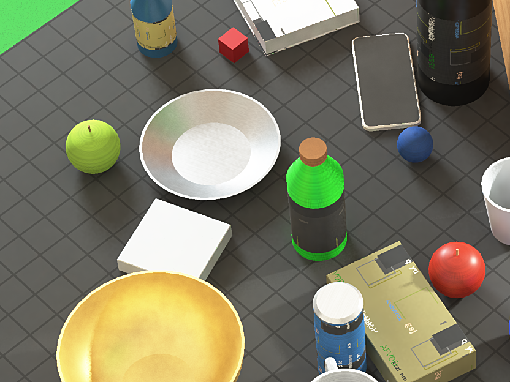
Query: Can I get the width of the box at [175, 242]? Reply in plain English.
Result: 0.1 meters
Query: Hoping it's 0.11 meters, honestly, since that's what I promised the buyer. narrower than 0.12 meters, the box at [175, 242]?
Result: Yes.
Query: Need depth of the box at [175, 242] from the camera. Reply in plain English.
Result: Maybe 2.42 meters.
